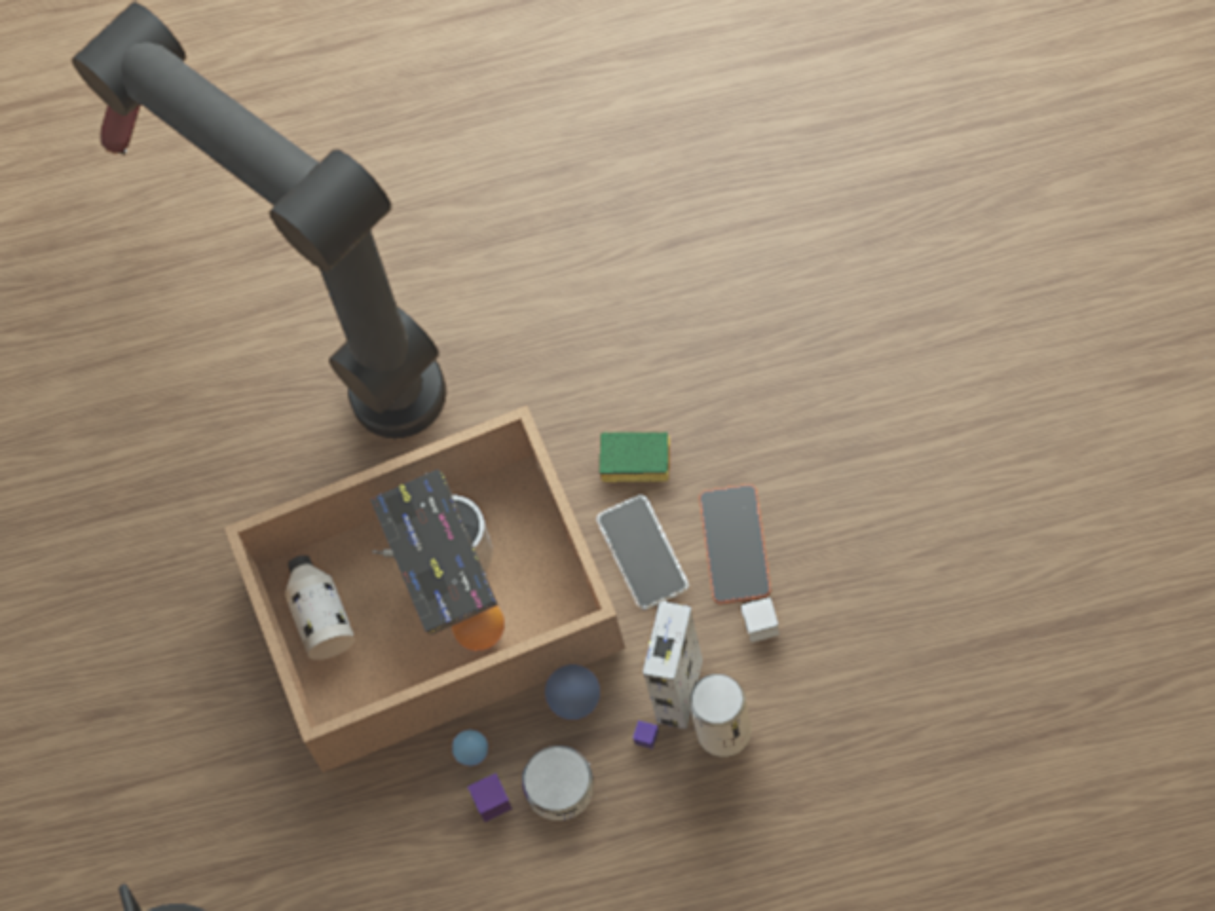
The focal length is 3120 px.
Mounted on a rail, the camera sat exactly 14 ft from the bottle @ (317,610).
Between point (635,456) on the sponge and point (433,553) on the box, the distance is 1 ft.
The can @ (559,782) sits 14 ft from the camera.
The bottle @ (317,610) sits 14 ft from the camera.
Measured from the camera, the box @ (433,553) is 14 ft away.
